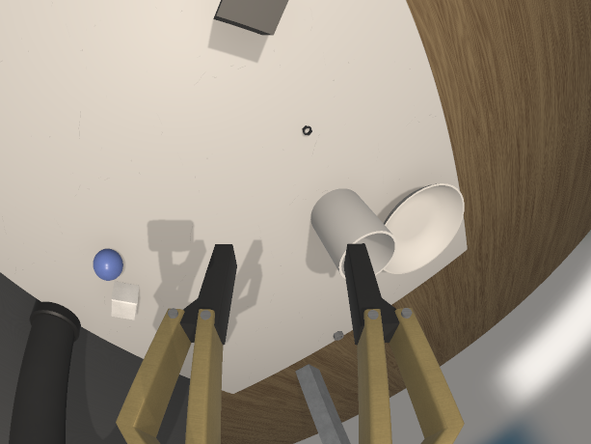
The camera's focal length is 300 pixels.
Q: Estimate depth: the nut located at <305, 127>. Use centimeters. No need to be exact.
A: Approximately 32 centimeters
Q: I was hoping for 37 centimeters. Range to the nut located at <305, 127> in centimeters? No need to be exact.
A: Approximately 32 centimeters
